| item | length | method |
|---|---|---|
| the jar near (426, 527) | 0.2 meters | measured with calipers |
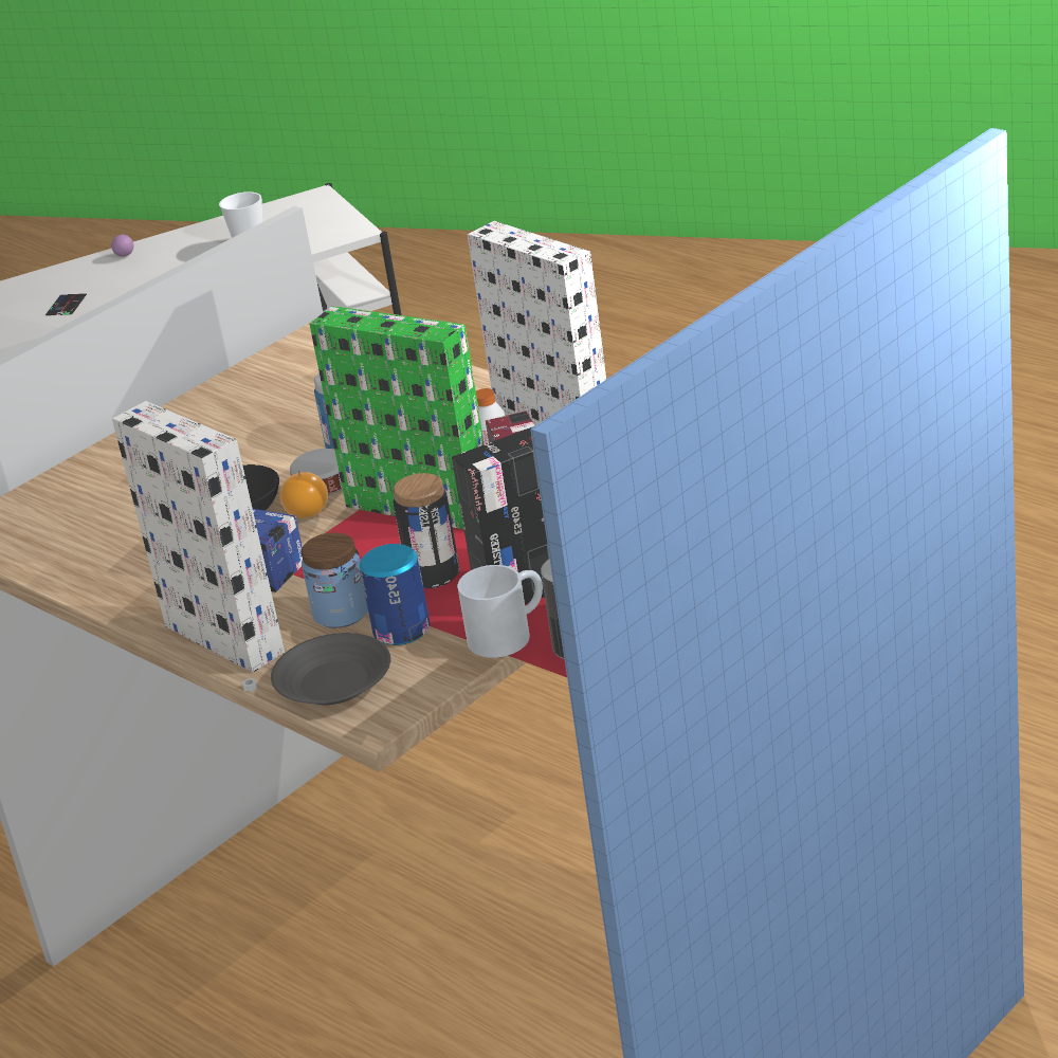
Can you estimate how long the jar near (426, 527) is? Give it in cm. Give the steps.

Real size = 20.0 cm (given)
So the length is 20.0 cm.
